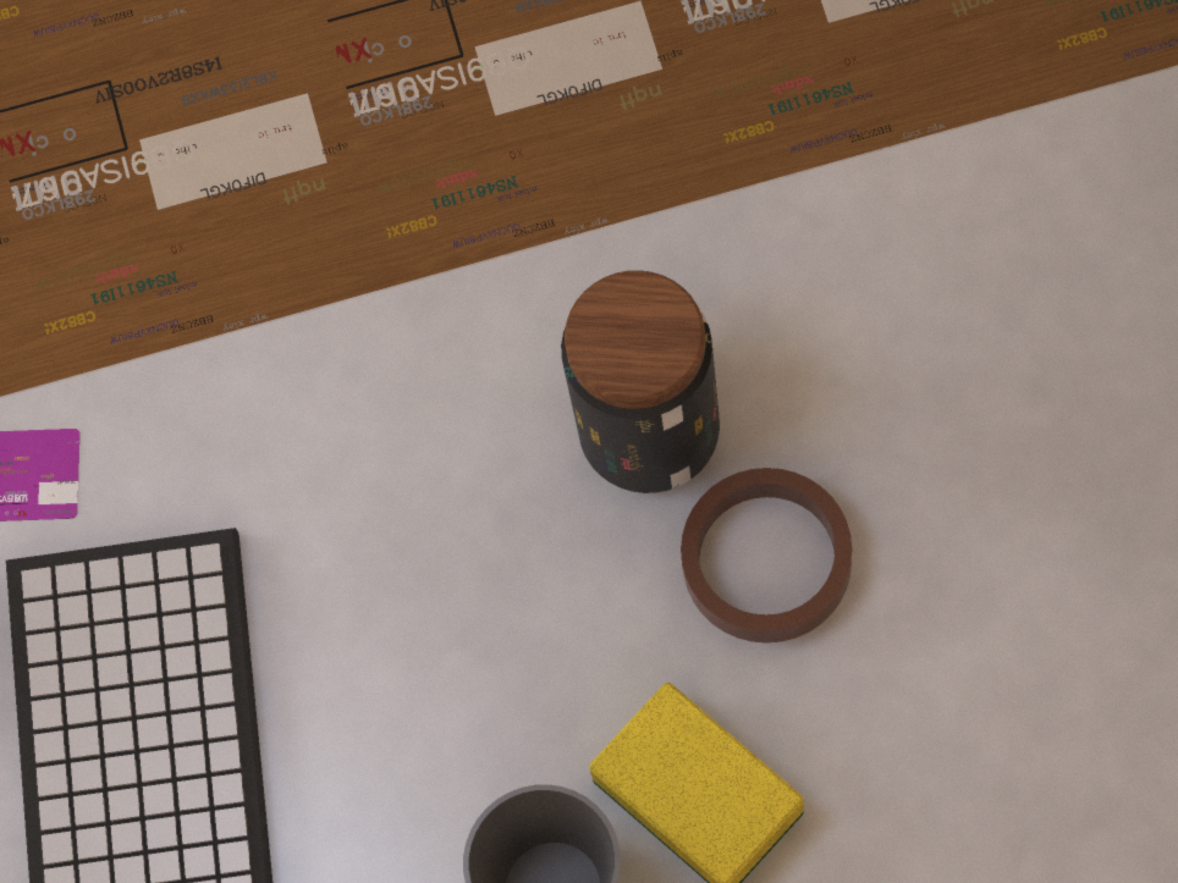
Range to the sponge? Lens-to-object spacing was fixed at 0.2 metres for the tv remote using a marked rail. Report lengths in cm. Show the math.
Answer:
Actual size ≈ 6.8 cm
Endpoints: (654, 836), (737, 741)
Size in the image = √((737 - 654)² + (836 - 741)²) = 126 px
Focal length ≈ 3210 px
Depth = focal length × actual size / size in the image = 3210 × 6.8 / 126 = 173.2 cm
